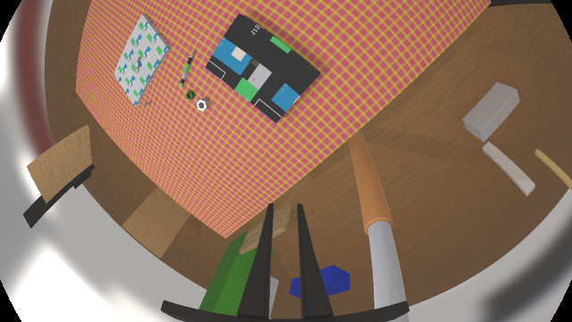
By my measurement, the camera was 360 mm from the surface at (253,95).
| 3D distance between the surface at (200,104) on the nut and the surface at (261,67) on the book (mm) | 184 |
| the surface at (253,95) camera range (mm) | 360 |
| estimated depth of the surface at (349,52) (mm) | 308 |
